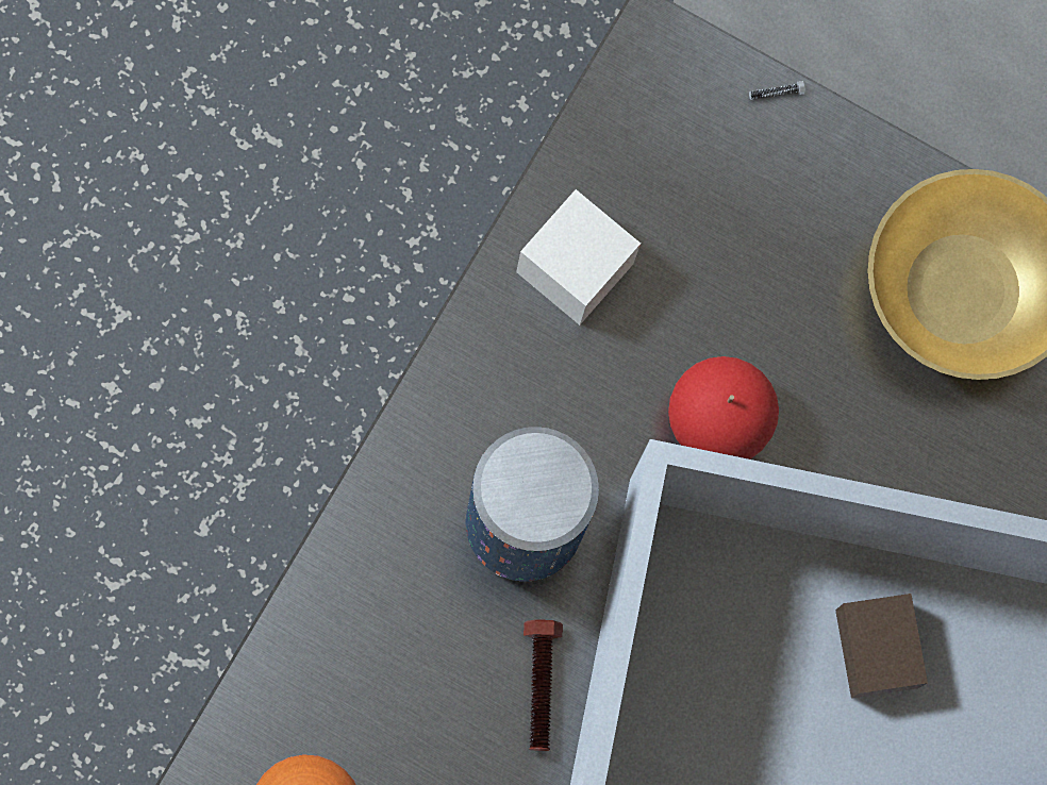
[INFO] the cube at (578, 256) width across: 5 cm.
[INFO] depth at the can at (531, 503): 155 cm.
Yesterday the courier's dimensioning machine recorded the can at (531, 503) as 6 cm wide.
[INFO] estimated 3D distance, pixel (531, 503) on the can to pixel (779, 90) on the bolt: 30 cm.
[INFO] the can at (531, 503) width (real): 6 cm.
